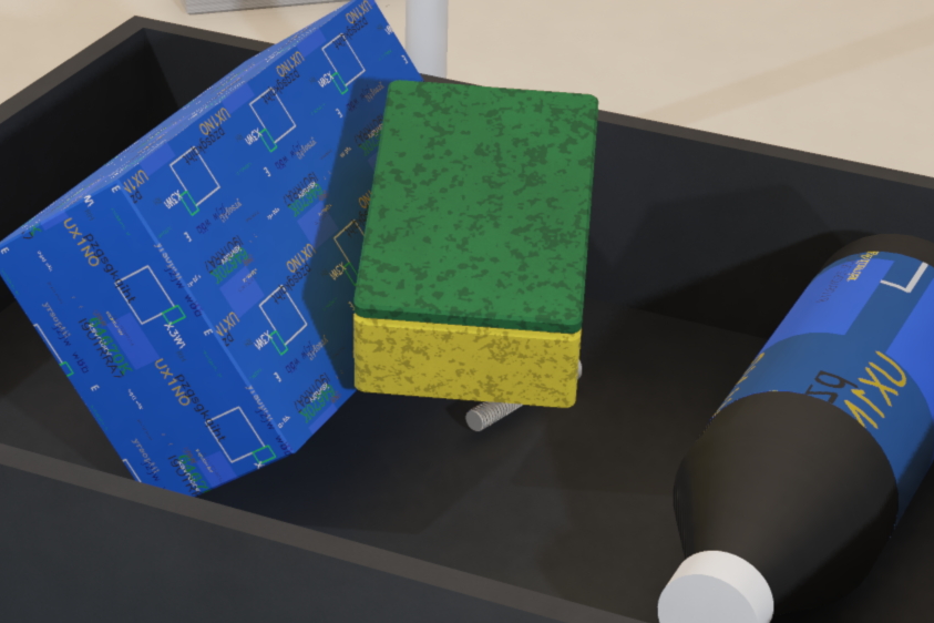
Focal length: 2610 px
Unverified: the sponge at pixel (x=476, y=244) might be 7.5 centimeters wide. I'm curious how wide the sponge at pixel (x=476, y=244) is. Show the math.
Distance from the camera ≈ 80.9 cm
Endpoints: (365, 234), (586, 251)
Size in pixels = √((586 - 365)² + (251 - 234)²) = 222 px
Physical size = distance from the camera · size in pixels / focal length = 80.9 · 222 / 2610 = 6.9 cm
